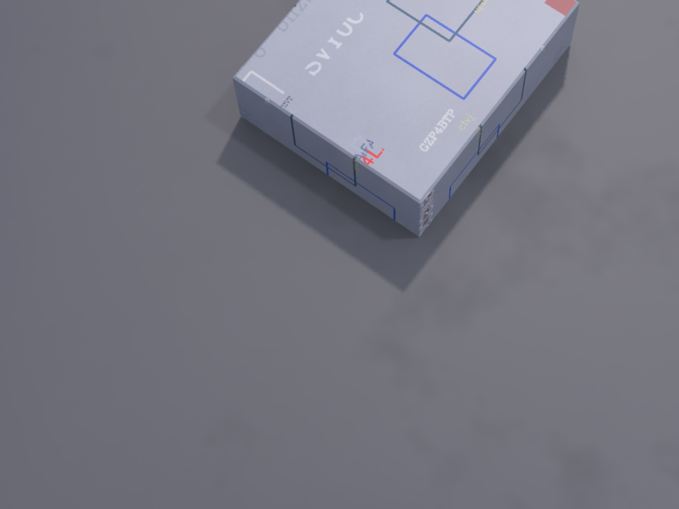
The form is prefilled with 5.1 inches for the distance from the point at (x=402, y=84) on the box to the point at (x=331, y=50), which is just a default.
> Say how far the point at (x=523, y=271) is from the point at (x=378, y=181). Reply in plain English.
My estimate is 2.2 inches.
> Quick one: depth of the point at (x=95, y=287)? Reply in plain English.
Looks like 19.2 inches.
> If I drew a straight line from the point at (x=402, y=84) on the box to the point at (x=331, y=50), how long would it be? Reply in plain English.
It comes to 1 inch.
